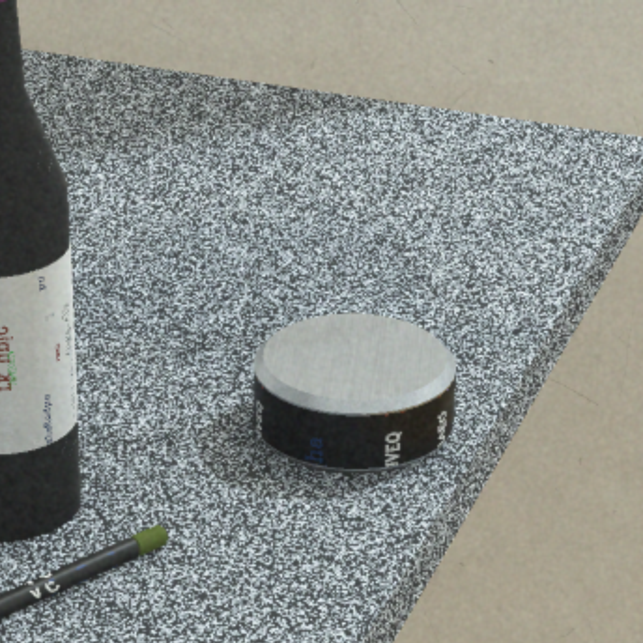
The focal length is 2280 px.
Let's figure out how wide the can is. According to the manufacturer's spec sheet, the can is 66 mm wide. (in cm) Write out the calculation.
Physical span = 6.6 cm (given)
No estimate is needed, so the answer is 6.6 cm.
